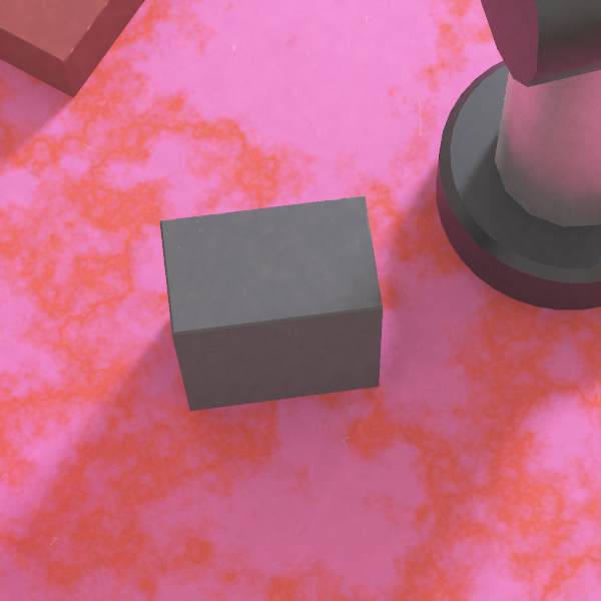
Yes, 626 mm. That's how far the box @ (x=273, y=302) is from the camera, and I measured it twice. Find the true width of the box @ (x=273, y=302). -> 71 mm wide.
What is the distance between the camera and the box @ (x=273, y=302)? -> The camera is 626 mm from the box @ (x=273, y=302).
